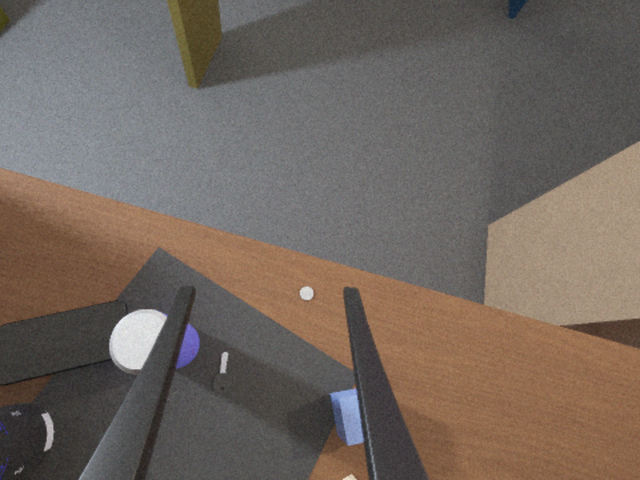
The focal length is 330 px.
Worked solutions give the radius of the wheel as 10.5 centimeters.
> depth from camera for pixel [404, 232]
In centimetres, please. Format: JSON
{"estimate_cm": 136.2}
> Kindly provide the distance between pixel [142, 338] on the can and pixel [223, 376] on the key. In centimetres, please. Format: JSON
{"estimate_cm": 14.8}
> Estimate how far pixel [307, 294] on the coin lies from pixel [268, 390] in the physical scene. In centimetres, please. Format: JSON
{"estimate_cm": 12.6}
